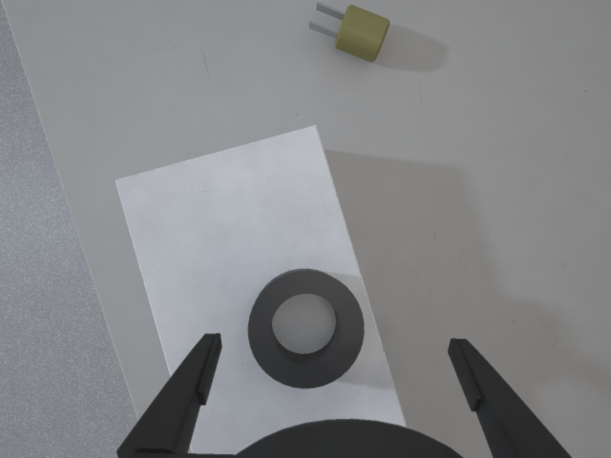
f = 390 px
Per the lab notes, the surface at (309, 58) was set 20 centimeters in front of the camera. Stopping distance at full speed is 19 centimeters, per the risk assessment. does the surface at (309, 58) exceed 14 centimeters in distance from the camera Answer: Yes.
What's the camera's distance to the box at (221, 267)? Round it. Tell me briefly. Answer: 16 centimeters from the camera.
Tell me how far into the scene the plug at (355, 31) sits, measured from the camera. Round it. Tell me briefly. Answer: 18 centimeters from the camera.
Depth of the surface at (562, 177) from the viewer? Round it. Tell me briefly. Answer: 21 centimeters.
